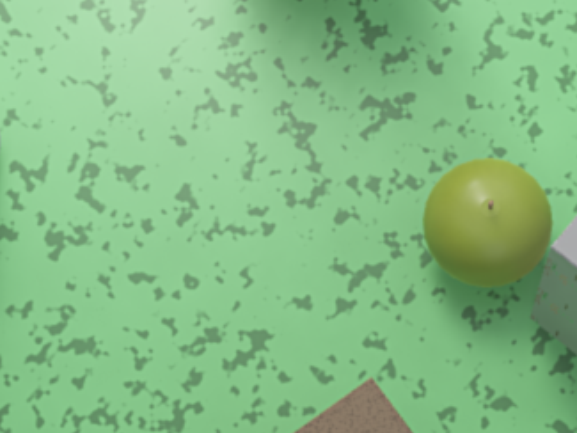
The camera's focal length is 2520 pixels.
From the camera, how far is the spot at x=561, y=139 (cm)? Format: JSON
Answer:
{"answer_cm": 135}
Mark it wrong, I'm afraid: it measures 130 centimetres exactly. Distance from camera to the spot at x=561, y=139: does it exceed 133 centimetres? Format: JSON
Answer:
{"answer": false}
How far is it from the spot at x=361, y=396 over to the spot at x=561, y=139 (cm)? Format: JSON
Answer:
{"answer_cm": 20}
